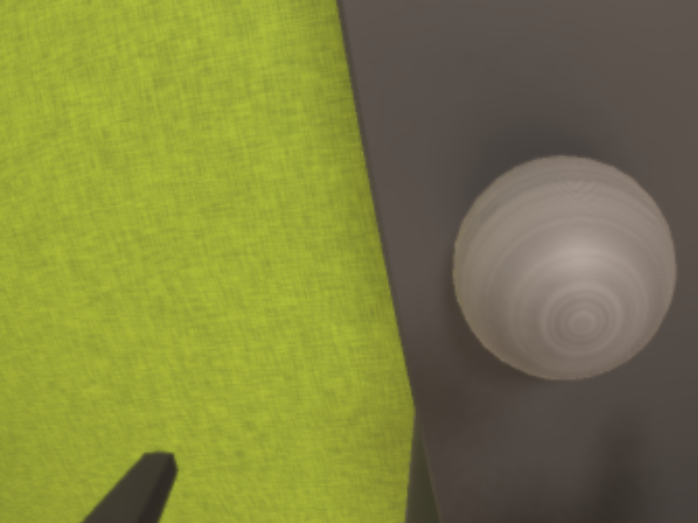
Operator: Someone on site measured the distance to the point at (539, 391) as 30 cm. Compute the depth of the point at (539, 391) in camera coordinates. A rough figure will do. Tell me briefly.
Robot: Depth: 30 cm.
